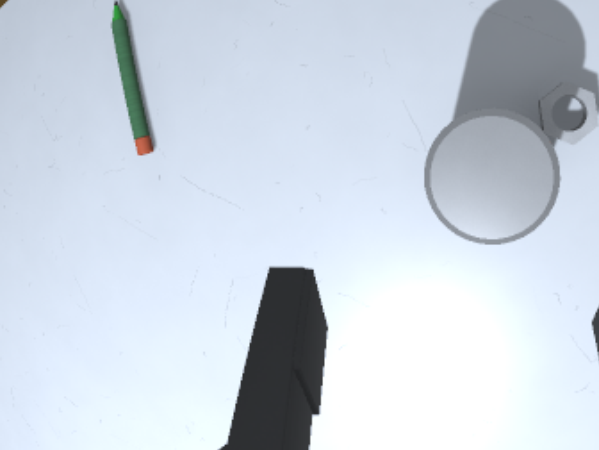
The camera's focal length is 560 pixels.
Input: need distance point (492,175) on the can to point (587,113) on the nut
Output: About 0.115 m
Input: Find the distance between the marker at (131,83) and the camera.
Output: About 0.461 m
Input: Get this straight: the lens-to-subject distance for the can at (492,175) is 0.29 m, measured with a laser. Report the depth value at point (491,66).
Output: About 0.383 m
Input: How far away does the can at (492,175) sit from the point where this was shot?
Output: 0.29 m
